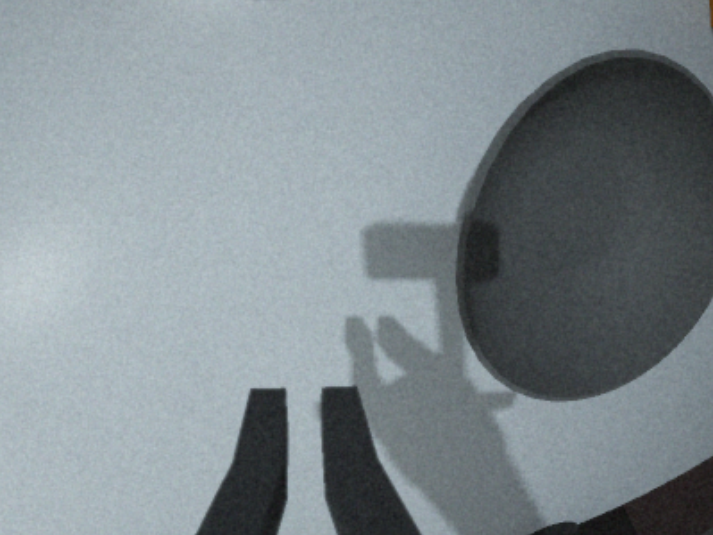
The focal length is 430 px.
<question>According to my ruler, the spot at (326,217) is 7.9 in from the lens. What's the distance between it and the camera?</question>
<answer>Based on your figure, 7.9 in.</answer>
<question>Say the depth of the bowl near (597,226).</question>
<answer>That's 8.3 in.</answer>
